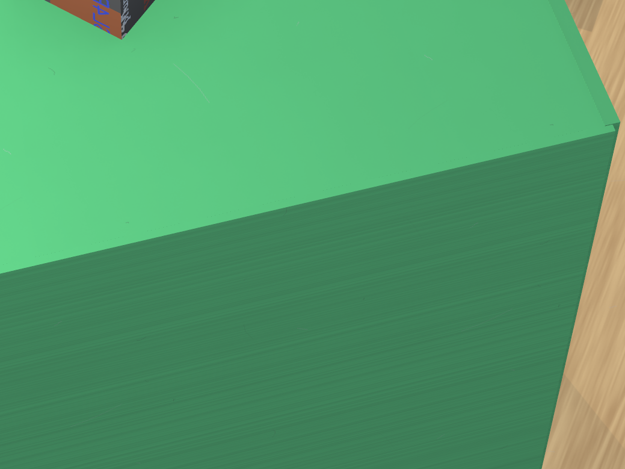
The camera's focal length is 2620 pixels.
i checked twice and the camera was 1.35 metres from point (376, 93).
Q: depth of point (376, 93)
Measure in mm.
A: 1350 millimeters.
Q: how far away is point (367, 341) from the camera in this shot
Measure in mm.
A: Depth: 1443 millimeters.
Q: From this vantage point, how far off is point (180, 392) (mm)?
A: 1427 millimeters.
